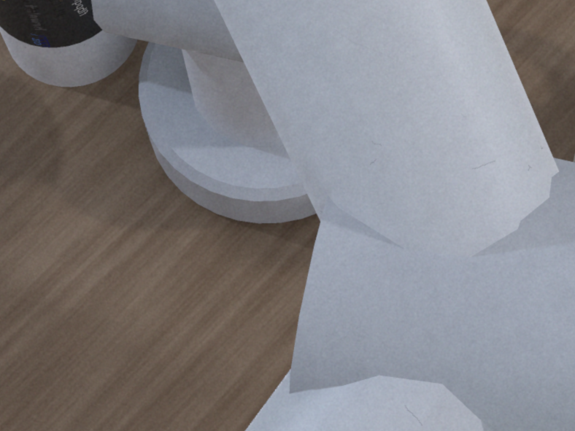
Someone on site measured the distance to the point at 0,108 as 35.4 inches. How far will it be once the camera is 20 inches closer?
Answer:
15.4 inches
